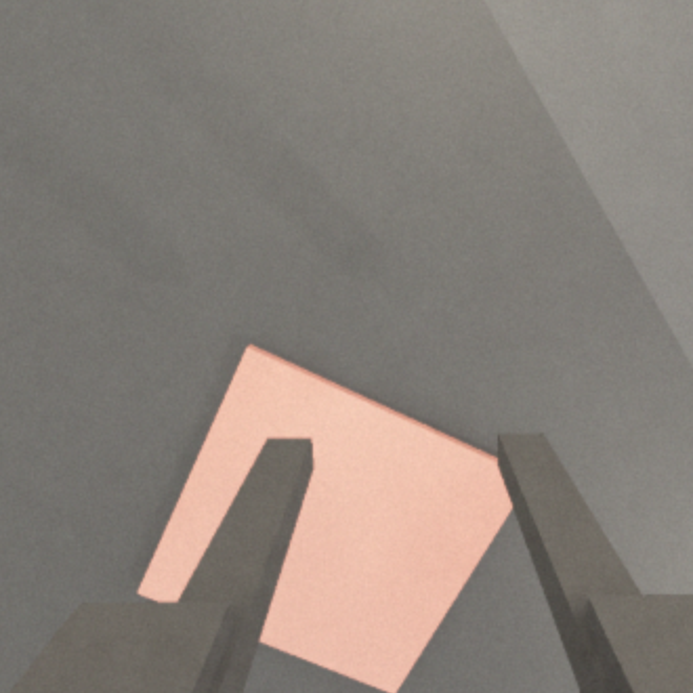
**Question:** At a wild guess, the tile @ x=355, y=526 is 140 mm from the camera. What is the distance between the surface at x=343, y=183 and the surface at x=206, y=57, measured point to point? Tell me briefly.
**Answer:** 52 mm or so.

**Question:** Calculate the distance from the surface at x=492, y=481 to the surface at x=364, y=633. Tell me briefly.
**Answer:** 78 mm or so.

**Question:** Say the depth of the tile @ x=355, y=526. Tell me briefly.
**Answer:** Close to 171 mm.

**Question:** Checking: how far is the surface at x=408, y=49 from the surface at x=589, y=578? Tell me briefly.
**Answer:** Approximately 135 mm.

